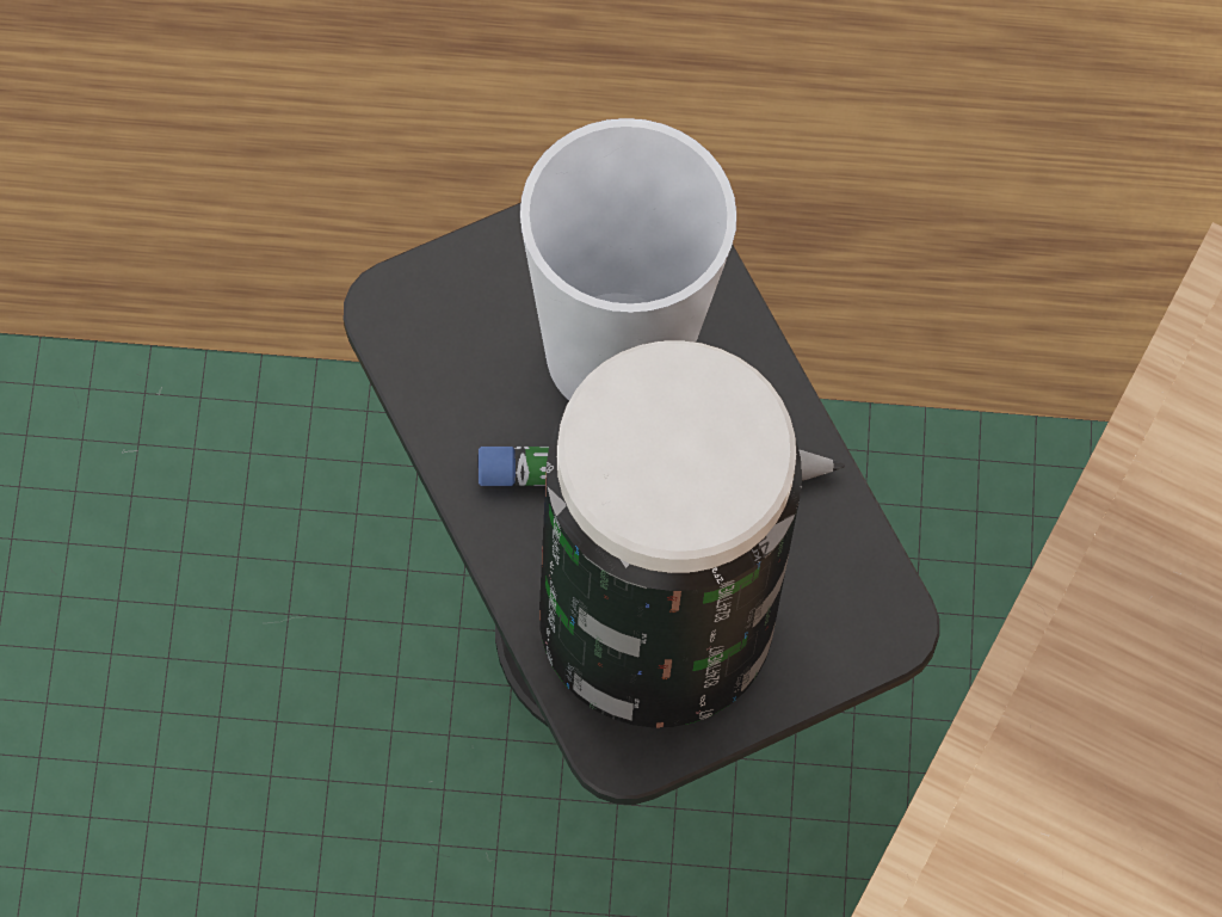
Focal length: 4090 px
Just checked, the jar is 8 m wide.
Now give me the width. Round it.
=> About 8 cm, going by the photo. Is 8 m a typo?
